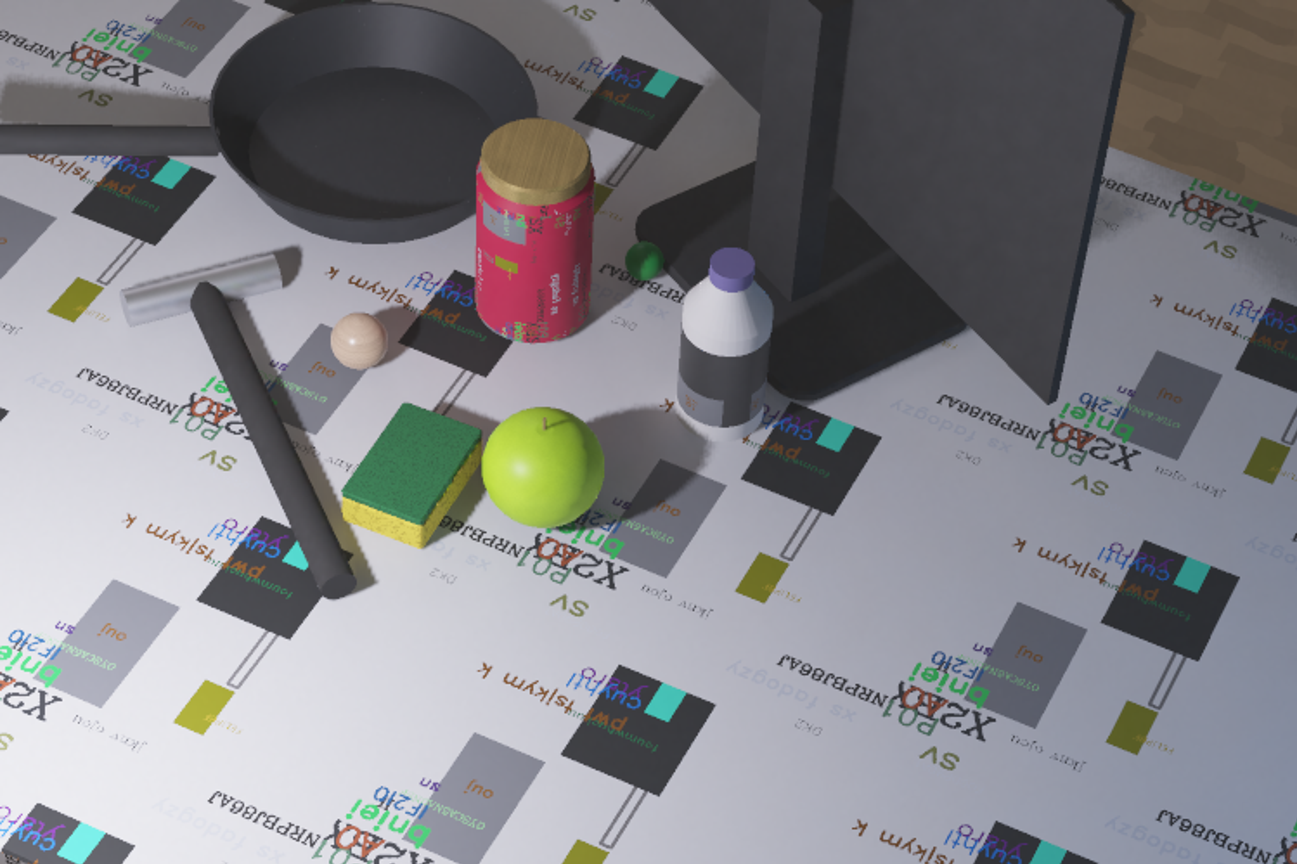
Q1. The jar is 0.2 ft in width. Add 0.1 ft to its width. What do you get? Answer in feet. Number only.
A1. 0.3

